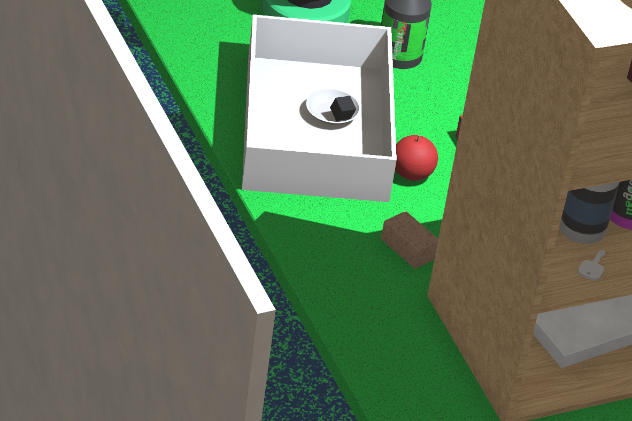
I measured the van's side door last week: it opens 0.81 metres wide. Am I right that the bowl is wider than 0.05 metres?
Yes
